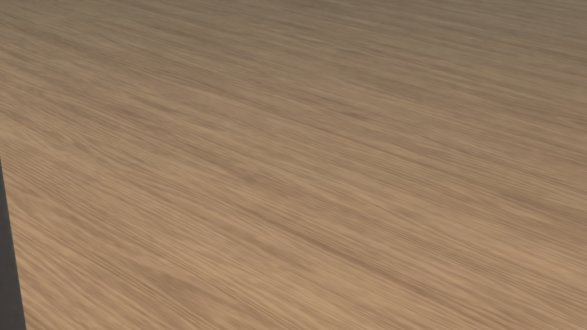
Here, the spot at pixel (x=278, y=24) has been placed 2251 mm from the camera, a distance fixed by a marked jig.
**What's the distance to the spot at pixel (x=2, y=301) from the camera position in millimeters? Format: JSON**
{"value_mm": 407}

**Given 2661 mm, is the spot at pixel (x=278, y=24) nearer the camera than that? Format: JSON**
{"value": true}

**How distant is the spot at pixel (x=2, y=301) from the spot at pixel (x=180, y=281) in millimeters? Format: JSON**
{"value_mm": 542}

